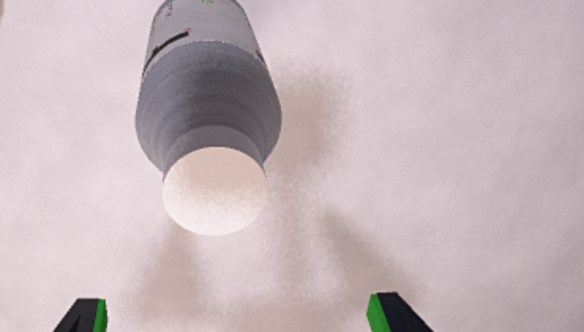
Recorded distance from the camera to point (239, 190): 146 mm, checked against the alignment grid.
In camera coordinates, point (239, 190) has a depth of 146 mm.
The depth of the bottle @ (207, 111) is 154 mm.
